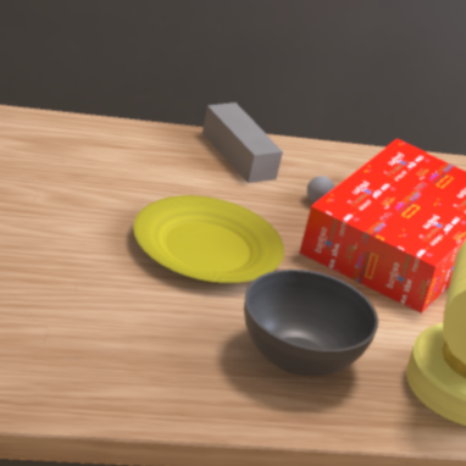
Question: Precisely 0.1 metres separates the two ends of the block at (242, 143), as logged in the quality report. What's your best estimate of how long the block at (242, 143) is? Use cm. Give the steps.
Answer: Physical size = 10.0 cm (from the question)
So the length is 10.0 cm.
